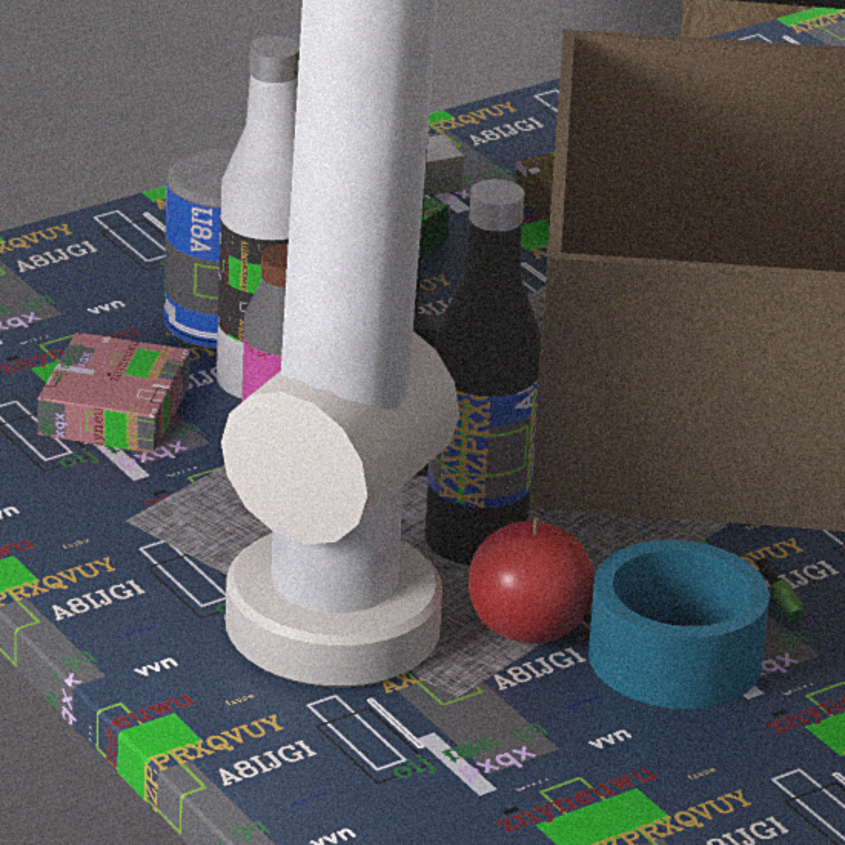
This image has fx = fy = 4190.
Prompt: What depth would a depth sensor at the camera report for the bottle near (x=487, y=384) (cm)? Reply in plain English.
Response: Maybe 237 cm.

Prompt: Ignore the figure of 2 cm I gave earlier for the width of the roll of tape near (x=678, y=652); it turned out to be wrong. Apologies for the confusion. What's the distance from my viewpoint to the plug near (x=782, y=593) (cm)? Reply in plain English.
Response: It's about 239 cm away.

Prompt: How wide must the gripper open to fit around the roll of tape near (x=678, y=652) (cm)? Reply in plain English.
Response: roughly 9 cm

